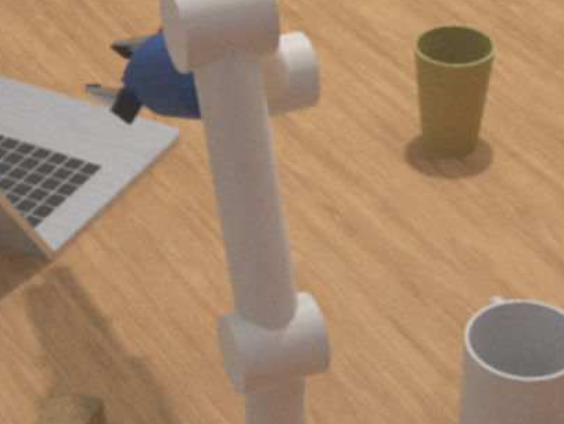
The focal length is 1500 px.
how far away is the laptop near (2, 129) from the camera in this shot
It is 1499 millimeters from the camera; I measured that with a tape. 1499 millimeters
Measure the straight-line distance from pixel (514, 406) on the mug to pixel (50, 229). 488 millimeters
